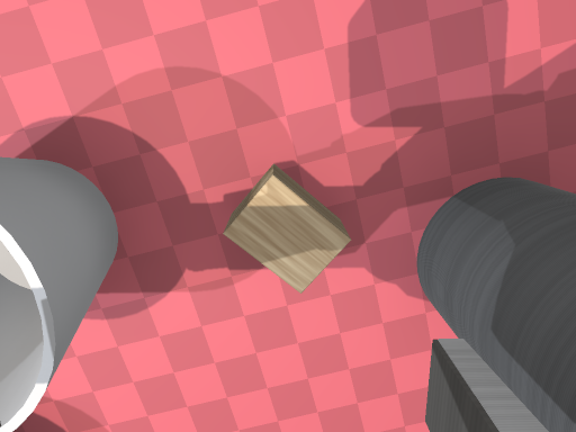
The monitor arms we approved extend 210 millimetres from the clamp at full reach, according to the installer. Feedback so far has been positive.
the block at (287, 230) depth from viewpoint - 147 millimetres.
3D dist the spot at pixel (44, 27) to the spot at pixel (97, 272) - 98 millimetres.
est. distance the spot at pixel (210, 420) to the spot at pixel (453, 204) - 161 millimetres.
